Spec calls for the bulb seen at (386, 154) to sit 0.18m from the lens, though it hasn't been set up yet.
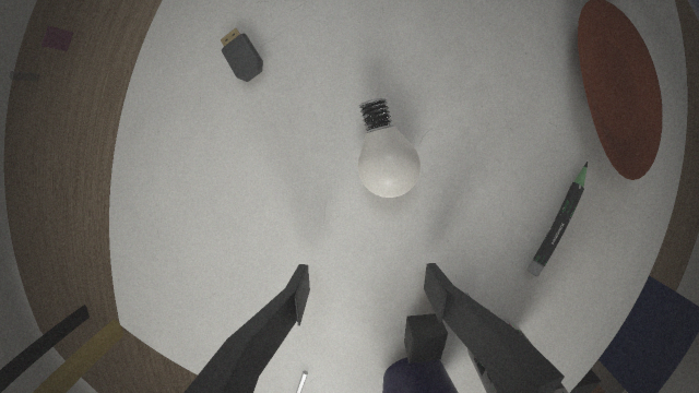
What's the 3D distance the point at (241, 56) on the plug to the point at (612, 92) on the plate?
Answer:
0.321m
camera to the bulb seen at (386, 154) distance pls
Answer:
0.128m
